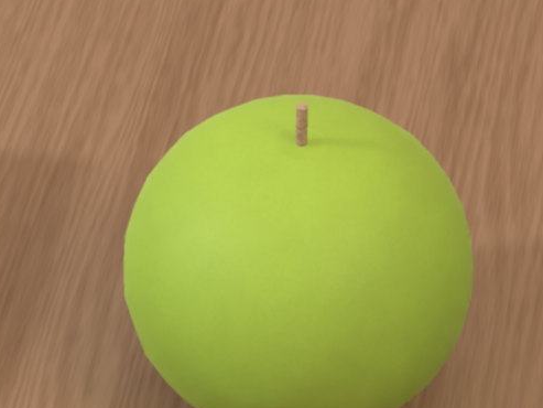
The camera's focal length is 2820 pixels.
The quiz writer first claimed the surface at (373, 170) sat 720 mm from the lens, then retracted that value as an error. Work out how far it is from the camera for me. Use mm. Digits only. 600
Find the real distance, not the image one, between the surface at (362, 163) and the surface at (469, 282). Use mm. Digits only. 39
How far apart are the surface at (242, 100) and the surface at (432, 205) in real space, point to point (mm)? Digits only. 132
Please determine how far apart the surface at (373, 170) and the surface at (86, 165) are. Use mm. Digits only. 127
